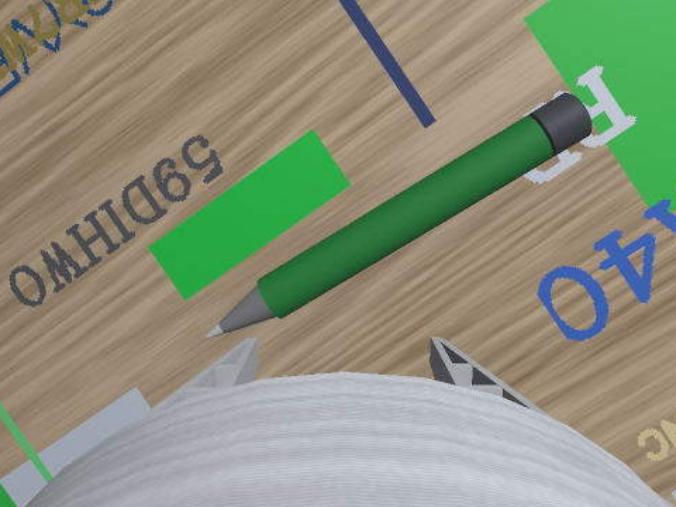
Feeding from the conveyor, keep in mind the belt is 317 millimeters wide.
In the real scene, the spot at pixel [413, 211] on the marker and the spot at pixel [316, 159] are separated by 37 millimeters, point to point.
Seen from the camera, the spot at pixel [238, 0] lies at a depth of 173 millimeters.
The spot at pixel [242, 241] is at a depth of 180 millimeters.
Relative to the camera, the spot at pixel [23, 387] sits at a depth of 192 millimeters.
